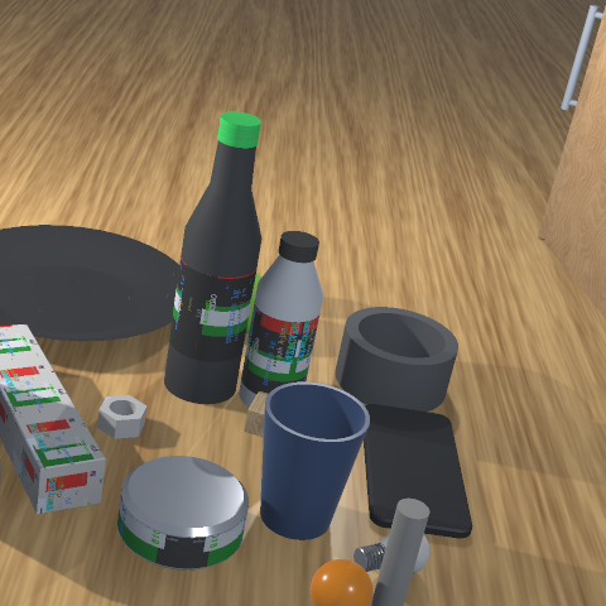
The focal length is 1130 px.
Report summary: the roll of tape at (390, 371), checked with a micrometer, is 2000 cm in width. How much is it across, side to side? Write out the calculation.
2000 cm can't be right, so I'll go by the picture.
Distance from the camera ≈ 95.3 cm
Edge pixels: (340, 347), (451, 371)
Size in the image = √((451 - 340)² + (371 - 347)²) = 114 px
True size = distance from the camera · size in the image / focal length = 95.3 · 114 / 1130 = 9.6 cm
